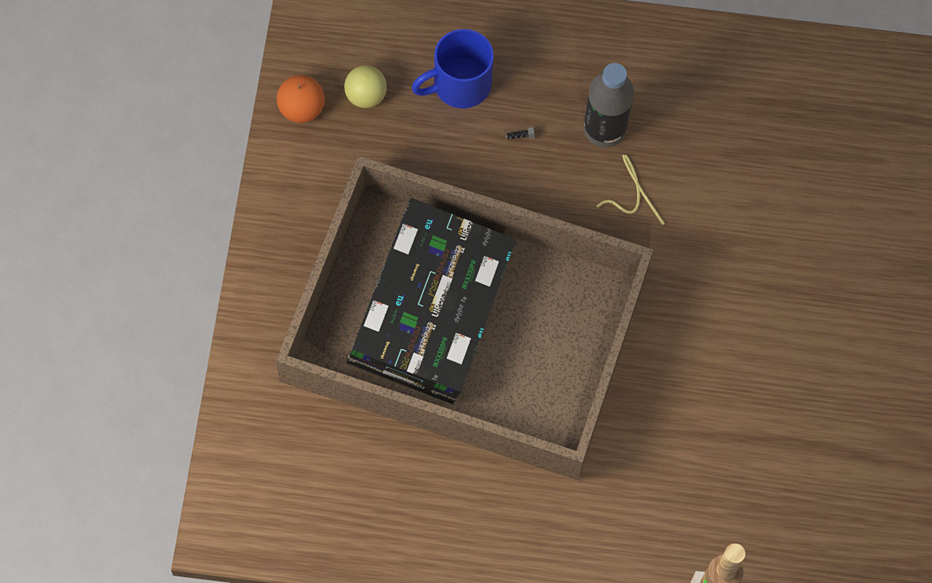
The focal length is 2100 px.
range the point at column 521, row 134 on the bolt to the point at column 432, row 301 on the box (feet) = 1
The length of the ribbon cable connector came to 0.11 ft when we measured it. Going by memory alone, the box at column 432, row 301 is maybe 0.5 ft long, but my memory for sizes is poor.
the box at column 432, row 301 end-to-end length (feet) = 0.7
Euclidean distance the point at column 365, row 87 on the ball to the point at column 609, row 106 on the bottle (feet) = 1.1
